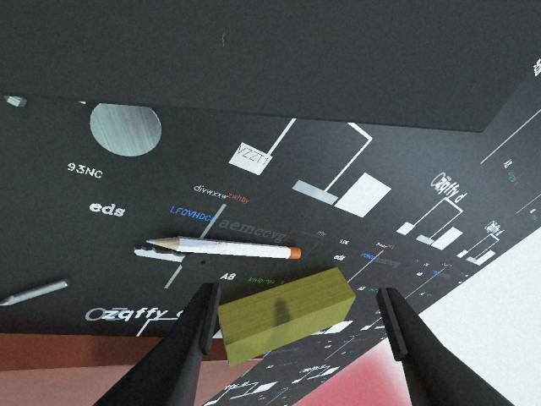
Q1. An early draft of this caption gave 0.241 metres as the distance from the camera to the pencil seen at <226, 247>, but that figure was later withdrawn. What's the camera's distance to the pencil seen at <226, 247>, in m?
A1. ~0.175 metres

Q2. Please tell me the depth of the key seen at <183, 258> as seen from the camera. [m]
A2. ~0.172 metres

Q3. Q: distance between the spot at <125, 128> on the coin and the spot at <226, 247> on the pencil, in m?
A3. ~0.093 metres

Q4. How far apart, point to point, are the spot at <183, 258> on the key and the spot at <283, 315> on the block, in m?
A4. ~0.108 metres

